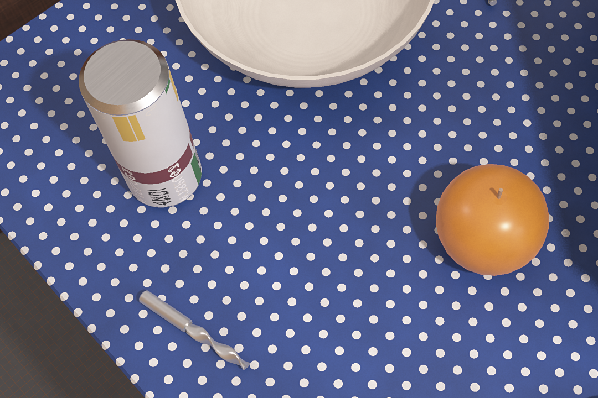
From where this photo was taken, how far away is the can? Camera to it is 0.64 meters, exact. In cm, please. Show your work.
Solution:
Distance from the camera = 64.0 cm (given)
No estimate is needed, so the answer is 64.0 cm.
